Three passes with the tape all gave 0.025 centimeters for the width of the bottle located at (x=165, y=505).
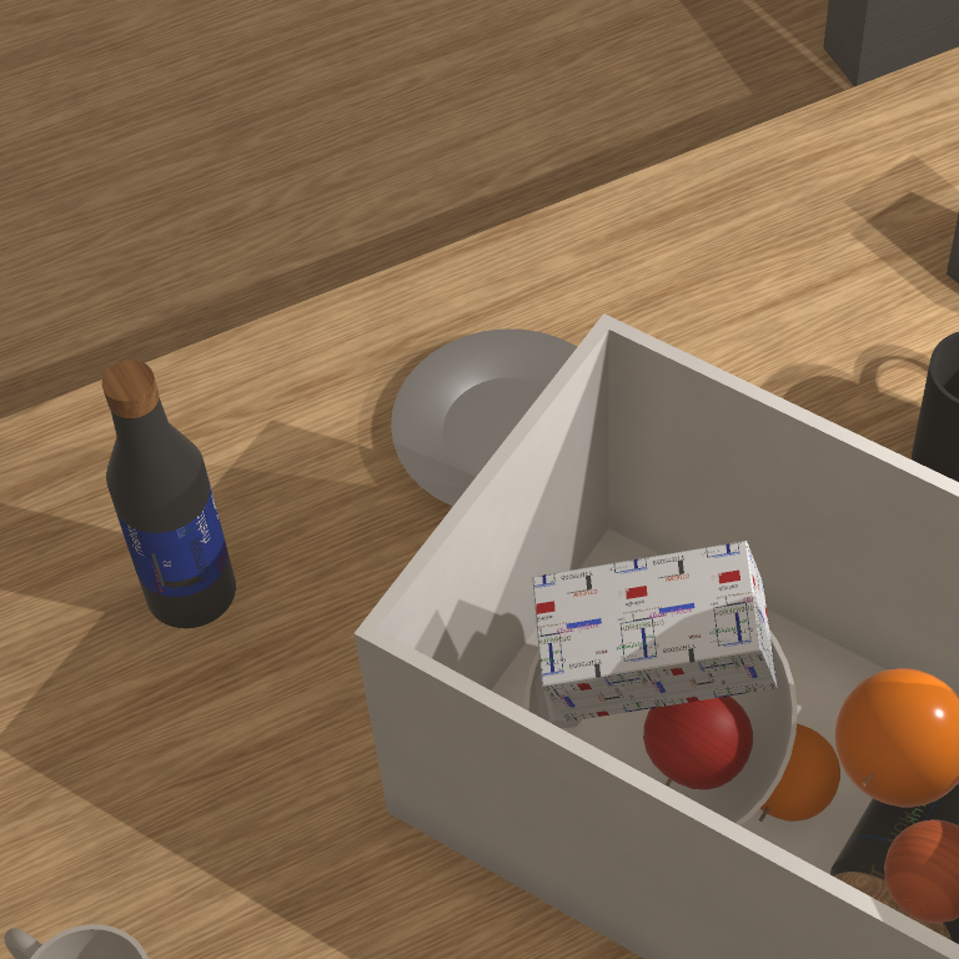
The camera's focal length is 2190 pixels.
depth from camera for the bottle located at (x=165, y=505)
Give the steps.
0.025 centimeters can't be right, so I'll go by the picture.
Real size ≈ 5.8 cm
Endpoints: (114, 506), (208, 480)
Apparent size = √((208 - 114)² + (506 - 480)²) = 98 px
Distance from the camera = focal length × real size / apparent size = 2190 × 5.8 / 98 = 129.6 cm
